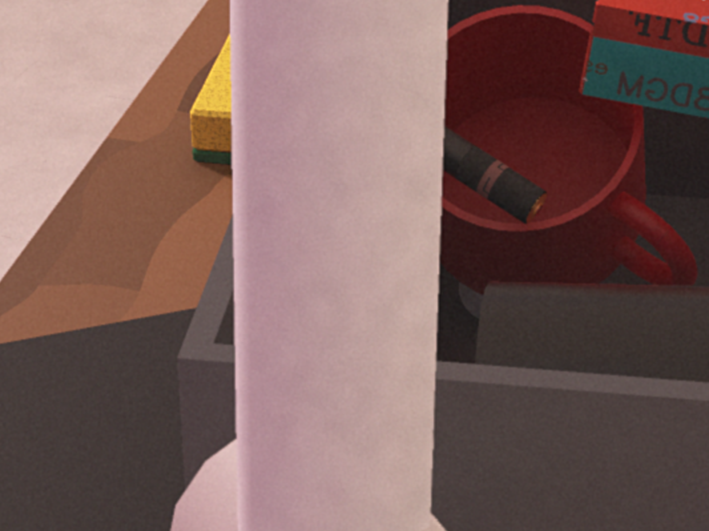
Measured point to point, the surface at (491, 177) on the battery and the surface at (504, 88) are 0.105 metres apart.
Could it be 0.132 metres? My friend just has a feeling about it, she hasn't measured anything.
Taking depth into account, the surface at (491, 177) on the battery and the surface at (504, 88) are 0.105 metres apart.
